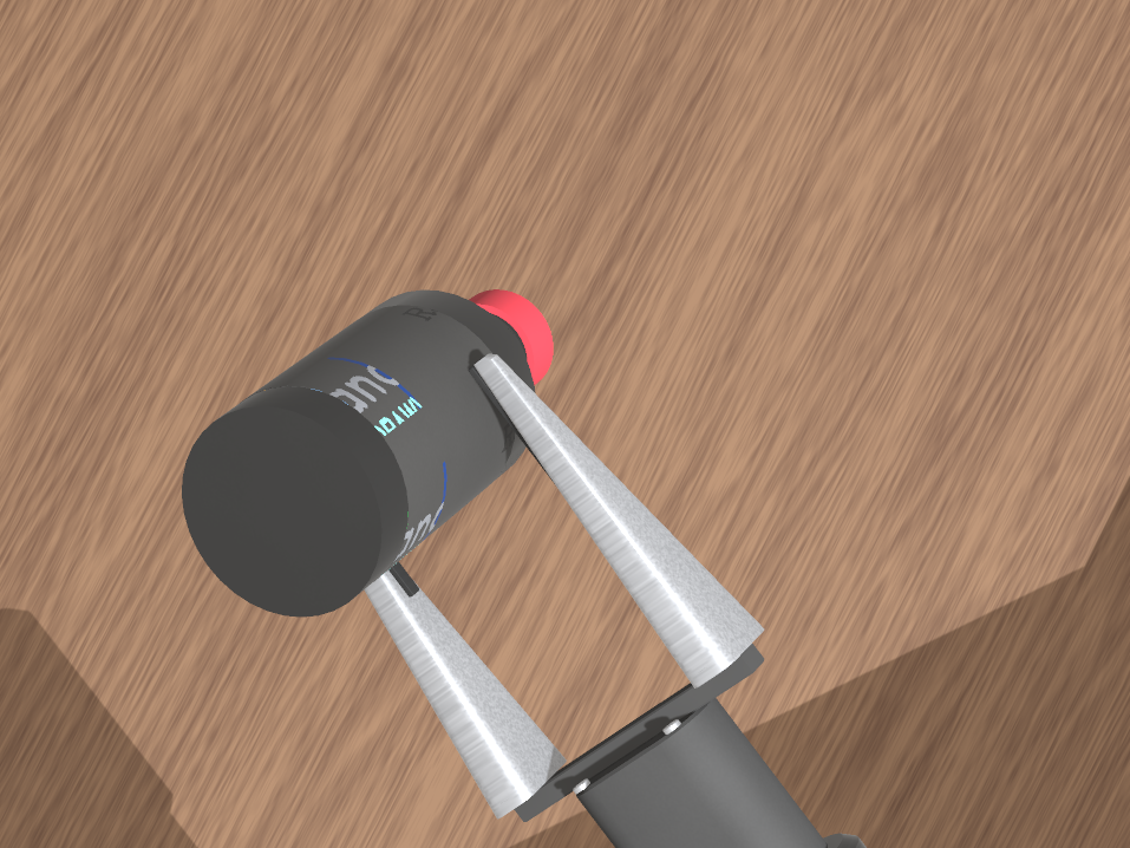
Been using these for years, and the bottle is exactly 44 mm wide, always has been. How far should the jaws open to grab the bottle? 44 mm
